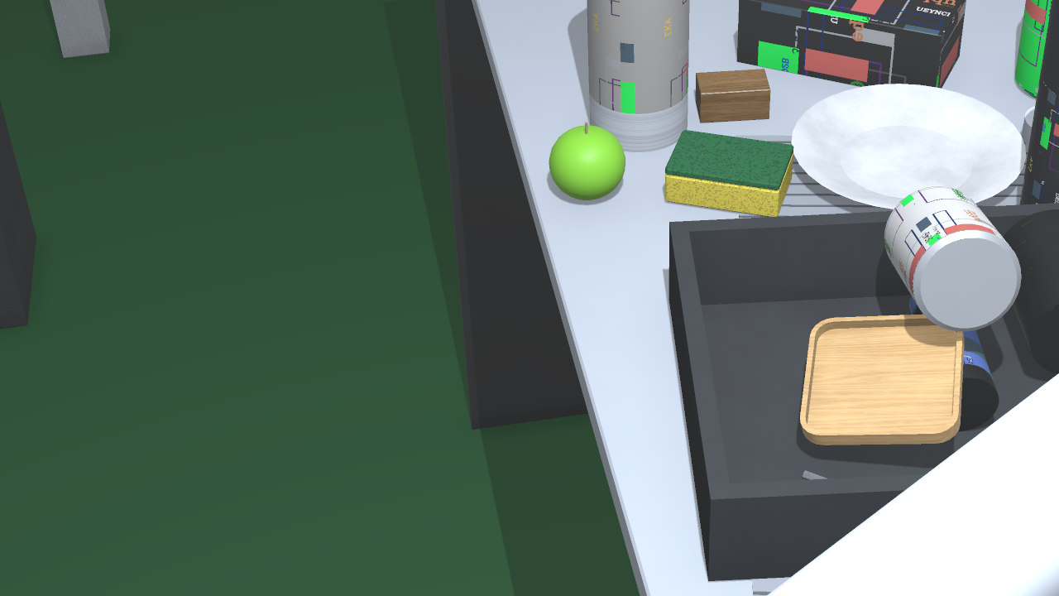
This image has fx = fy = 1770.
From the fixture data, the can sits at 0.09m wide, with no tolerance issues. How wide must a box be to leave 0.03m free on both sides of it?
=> That would be 0.15m.
